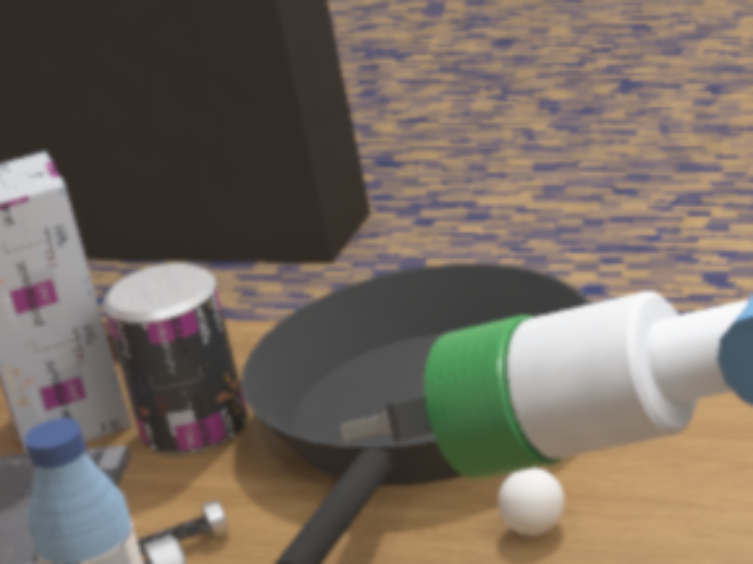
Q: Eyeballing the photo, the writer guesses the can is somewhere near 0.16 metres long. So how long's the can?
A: 0.13 metres
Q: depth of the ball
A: 1.33 metres
